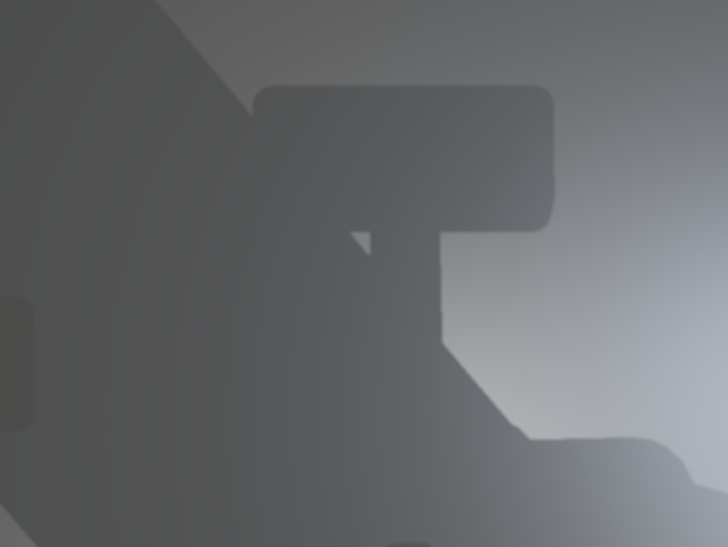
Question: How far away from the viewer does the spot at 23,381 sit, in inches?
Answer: About 9.2 inches.

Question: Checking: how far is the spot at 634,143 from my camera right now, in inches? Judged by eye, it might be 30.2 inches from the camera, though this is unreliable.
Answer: About 9.1 inches.

